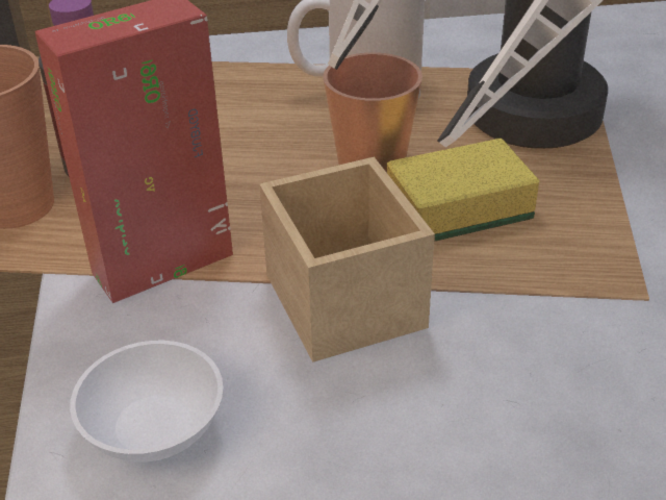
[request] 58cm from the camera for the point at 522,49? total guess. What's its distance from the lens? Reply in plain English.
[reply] 74.4cm, roughly.
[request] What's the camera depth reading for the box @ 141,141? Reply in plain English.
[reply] The depth is 57.4cm.
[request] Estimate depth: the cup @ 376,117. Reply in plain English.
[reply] 68.3cm from the camera.
